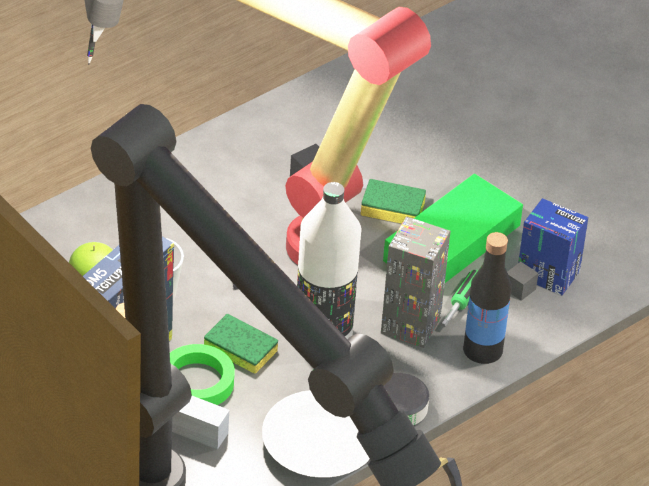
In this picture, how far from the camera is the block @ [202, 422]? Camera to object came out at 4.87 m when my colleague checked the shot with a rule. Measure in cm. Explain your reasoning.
Distance: about 487.0 cm (given)
So the depth is 487.0 cm.
